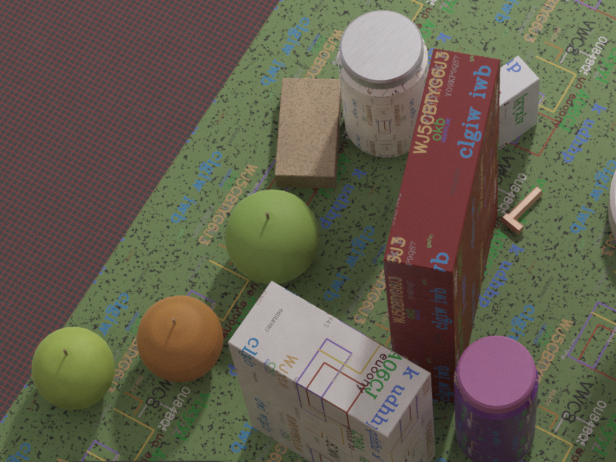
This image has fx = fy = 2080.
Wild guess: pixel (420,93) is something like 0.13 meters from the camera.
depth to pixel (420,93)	1.84 meters
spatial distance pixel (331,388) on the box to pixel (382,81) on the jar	0.31 meters
